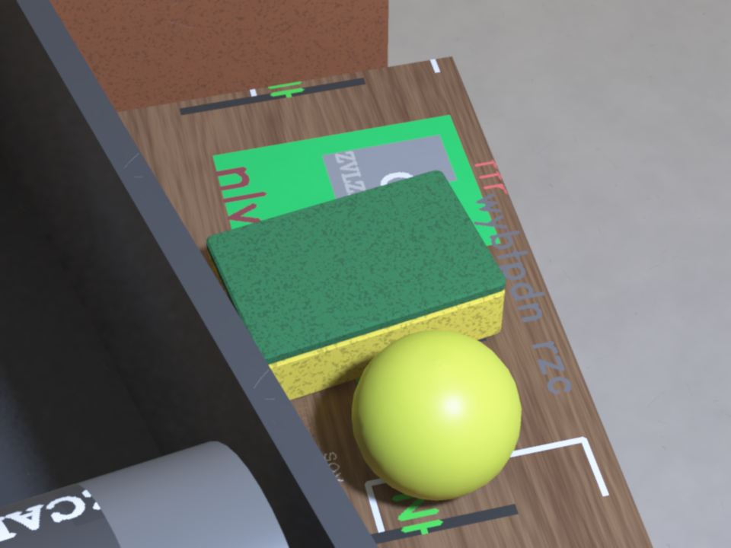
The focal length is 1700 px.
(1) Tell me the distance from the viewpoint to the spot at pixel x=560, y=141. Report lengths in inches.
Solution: ~78 inches
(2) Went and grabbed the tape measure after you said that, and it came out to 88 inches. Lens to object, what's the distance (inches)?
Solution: 88 inches
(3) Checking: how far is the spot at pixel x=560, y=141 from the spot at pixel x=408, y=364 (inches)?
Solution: ~61 inches
